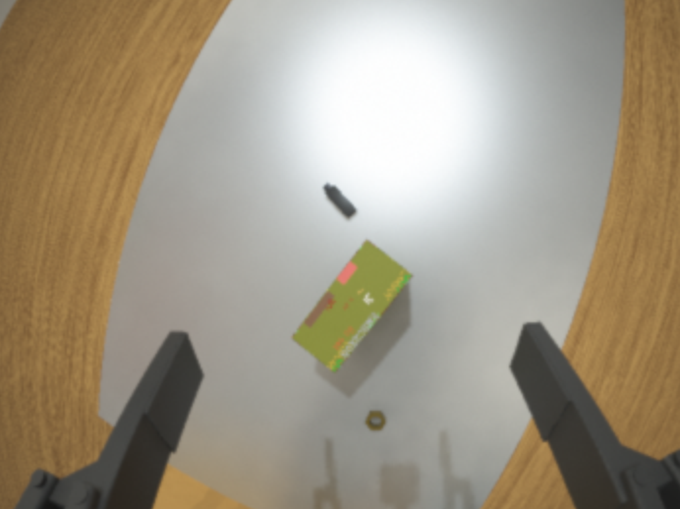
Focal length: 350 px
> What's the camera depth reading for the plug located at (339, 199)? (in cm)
34.4
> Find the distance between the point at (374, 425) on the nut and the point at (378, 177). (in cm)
25.5
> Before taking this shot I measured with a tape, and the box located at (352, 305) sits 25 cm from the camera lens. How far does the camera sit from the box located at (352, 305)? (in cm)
25
